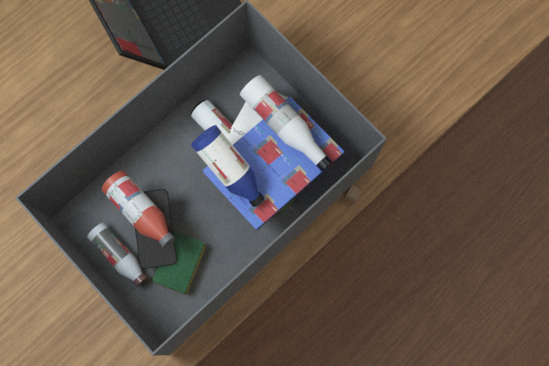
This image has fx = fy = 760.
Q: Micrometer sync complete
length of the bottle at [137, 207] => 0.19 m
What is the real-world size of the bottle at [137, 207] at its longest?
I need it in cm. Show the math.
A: Physical size = 19.0 cm (from the question)
There's nothing to calculate: the length is 19.0 cm.
